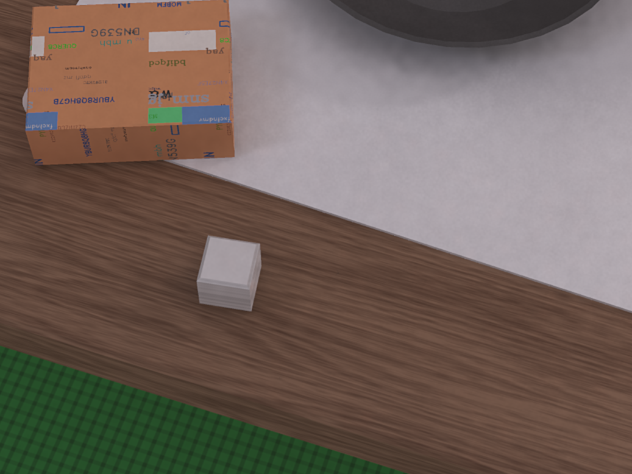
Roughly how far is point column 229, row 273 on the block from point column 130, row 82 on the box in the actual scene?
The distance from point column 229, row 273 on the block to point column 130, row 82 on the box is 98 mm.
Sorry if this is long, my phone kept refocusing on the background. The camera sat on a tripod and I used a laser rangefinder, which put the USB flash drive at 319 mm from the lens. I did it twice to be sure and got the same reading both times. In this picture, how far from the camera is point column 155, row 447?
The distance from the camera to point column 155, row 447 is 1434 mm.
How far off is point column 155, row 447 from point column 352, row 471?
A straight line from point column 352, row 471 to point column 155, row 447 would be 199 mm long.
